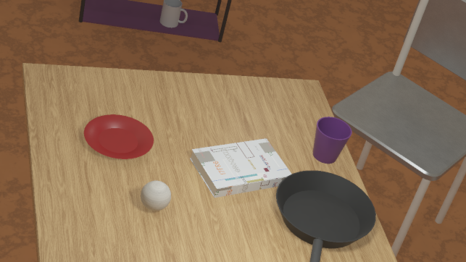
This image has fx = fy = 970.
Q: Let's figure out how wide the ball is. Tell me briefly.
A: That'd be about 0.2 feet.
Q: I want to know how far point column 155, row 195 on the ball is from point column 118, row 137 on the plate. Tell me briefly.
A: approx 0.9 feet
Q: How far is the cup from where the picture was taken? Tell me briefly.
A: It's 7.7 feet away.
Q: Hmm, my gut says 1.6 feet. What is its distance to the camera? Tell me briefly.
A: The cup sits about 7.7 feet away.
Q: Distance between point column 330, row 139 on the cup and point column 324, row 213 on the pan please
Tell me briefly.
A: Roughly 0.6 feet.
